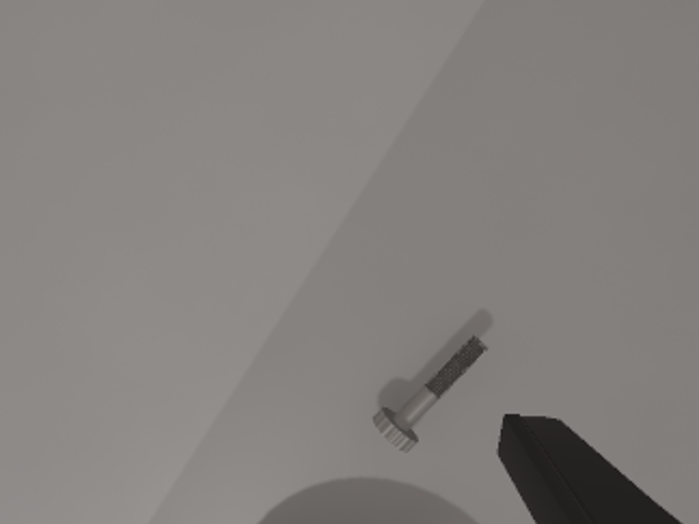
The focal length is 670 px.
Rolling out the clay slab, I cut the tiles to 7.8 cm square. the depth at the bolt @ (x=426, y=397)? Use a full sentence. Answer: The camera depth at the bolt @ (x=426, y=397) is 20.3 cm.
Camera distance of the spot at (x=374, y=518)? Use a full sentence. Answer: The spot at (x=374, y=518) sits 21.9 cm from the camera.
